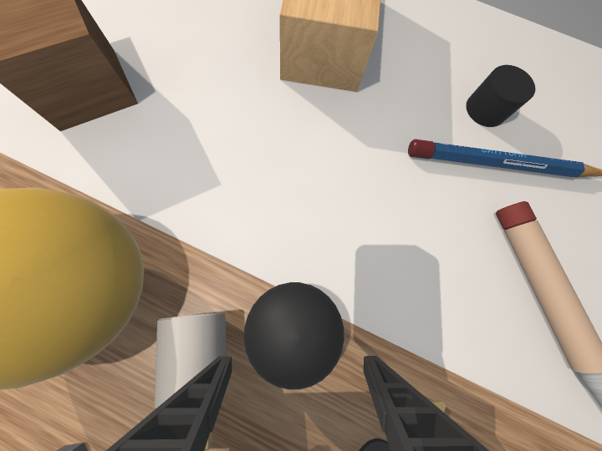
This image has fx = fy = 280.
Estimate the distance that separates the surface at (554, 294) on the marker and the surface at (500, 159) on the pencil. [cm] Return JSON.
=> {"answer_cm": 7.4}
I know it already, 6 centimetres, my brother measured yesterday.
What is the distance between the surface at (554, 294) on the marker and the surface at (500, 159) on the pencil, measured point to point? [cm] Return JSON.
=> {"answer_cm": 6}
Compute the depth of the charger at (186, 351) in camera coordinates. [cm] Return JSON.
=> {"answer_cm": 7.8}
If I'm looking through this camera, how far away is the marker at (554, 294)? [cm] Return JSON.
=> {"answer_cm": 10.8}
